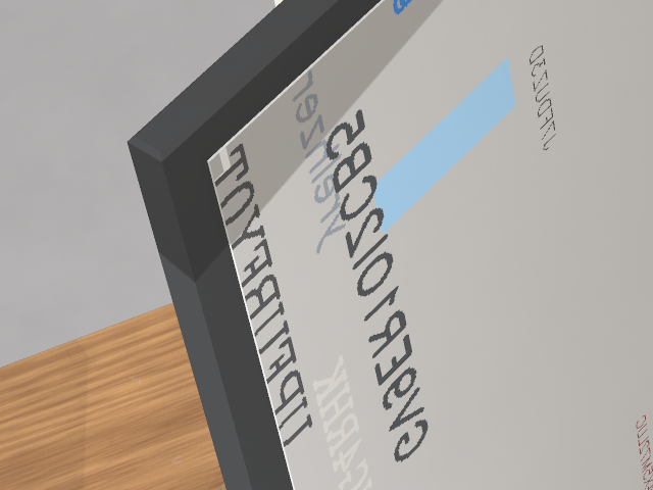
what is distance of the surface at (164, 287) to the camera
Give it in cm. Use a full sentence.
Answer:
The camera sees the surface at (164, 287) at a depth of 217.9 centimeters.
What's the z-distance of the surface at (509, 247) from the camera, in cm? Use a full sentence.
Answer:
The surface at (509, 247) is at a depth of 67.6 centimeters.
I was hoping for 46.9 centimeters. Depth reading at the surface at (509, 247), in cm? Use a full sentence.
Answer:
The surface at (509, 247) is at a depth of 67.6 centimeters.
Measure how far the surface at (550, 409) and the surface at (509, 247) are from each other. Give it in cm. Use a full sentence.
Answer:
The 3D distance between the surface at (550, 409) and the surface at (509, 247) comes to 5.4 centimeters.
